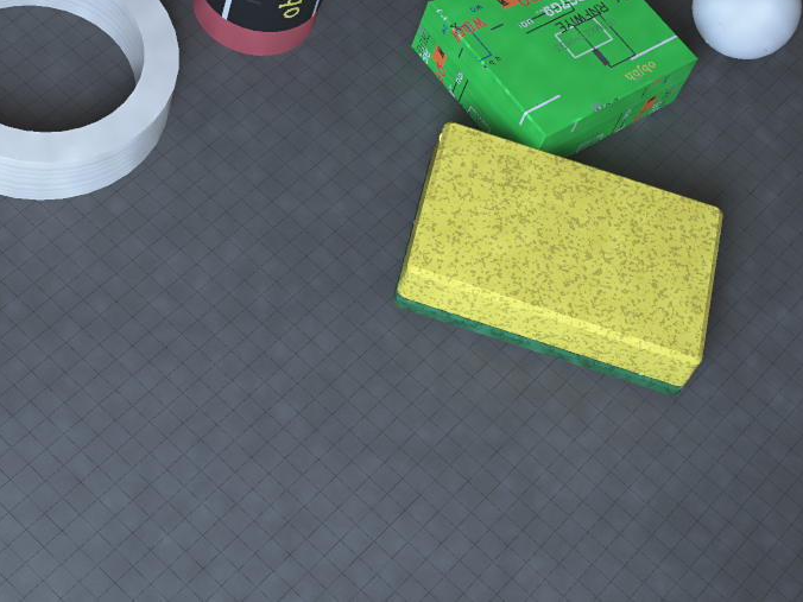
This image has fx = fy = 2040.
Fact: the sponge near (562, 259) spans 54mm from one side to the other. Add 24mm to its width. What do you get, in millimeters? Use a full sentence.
That would be 78mm.
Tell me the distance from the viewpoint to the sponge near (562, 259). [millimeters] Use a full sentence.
The range from the camera to the sponge near (562, 259) is 539mm.
